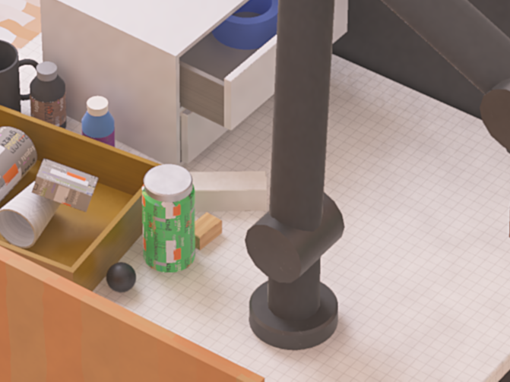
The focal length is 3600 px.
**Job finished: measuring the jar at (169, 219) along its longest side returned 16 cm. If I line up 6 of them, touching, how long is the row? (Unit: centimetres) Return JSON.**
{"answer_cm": 96}

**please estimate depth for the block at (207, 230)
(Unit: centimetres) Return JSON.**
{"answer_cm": 517}

